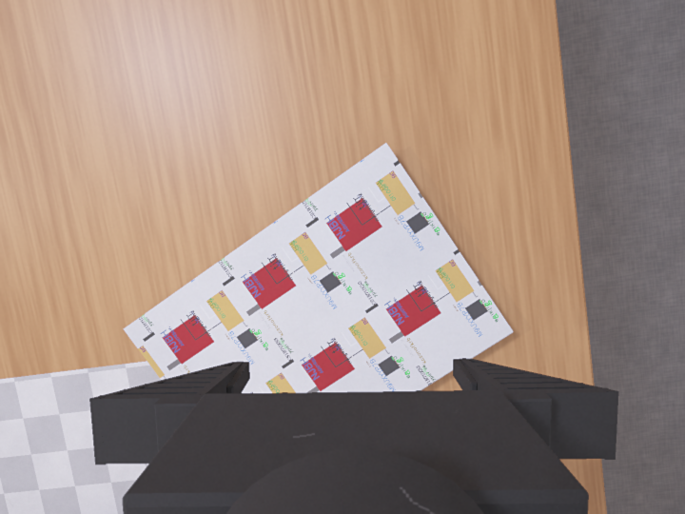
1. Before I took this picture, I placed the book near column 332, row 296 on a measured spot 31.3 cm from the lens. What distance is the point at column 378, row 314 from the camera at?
The point at column 378, row 314 has a depth from the camera of 31.3 cm.
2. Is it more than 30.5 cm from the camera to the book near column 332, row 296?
yes
